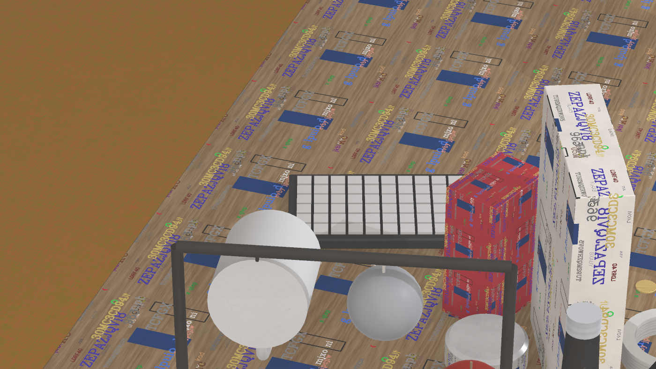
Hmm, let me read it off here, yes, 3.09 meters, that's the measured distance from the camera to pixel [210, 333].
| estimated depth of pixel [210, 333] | 3.09 meters |
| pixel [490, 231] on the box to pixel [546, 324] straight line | 0.14 meters |
